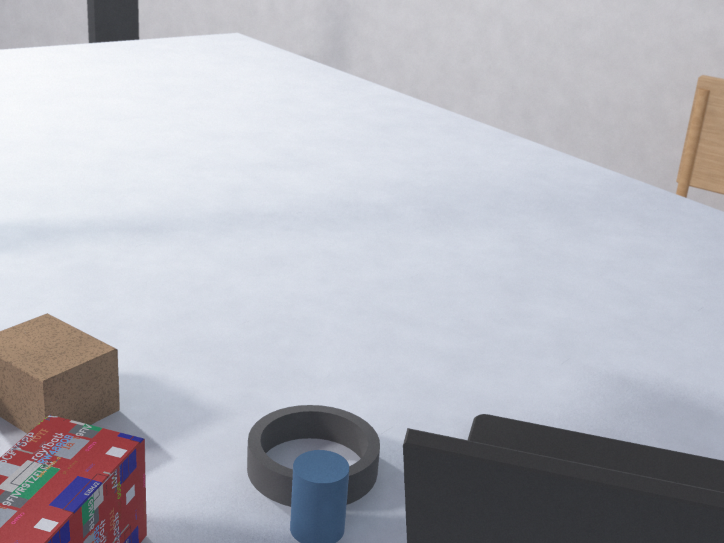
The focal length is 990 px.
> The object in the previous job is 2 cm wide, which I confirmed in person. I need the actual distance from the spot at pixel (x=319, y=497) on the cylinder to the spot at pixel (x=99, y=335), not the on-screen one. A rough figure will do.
I'd say 33 cm.
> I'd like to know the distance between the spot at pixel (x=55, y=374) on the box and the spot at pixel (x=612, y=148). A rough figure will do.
Close to 241 cm.
